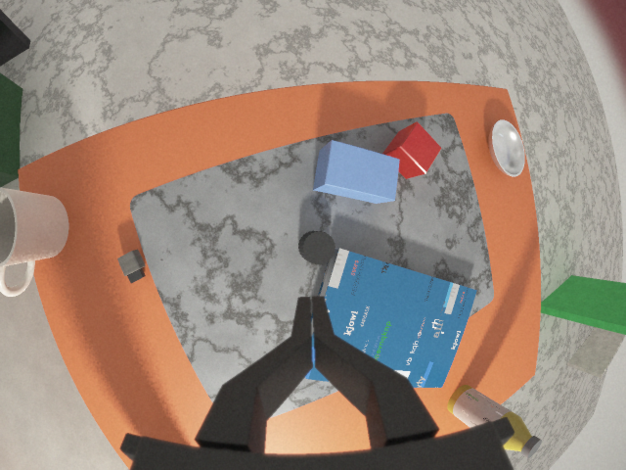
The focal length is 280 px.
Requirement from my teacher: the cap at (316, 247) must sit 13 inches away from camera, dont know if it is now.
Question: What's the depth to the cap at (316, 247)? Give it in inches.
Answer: 10.9

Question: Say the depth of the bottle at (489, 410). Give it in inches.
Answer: 11.6

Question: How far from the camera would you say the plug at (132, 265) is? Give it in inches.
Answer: 9.2

